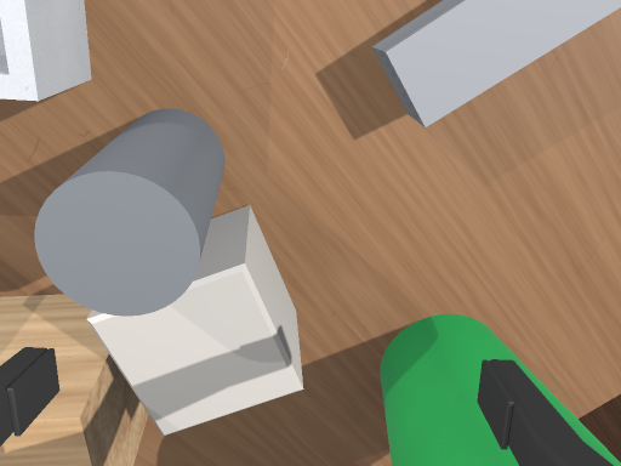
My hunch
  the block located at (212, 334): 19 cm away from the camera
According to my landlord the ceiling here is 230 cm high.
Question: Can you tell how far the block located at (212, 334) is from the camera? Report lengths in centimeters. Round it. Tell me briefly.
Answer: Around 15 cm.

